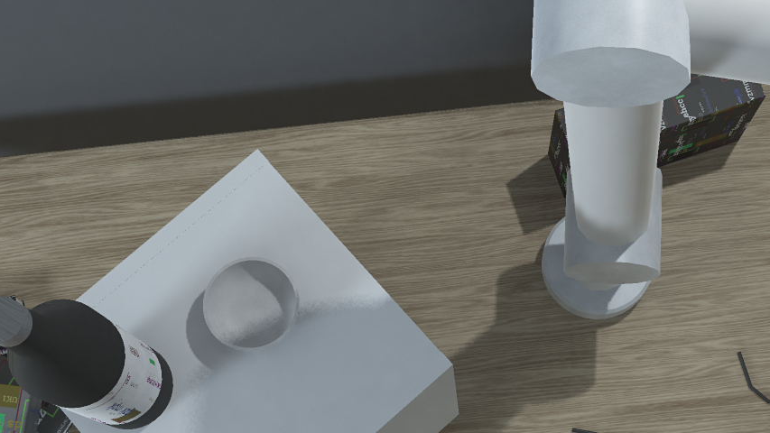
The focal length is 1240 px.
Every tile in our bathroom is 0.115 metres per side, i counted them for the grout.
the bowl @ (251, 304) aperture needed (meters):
0.083
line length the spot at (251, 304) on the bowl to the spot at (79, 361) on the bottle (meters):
0.238
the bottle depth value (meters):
0.874
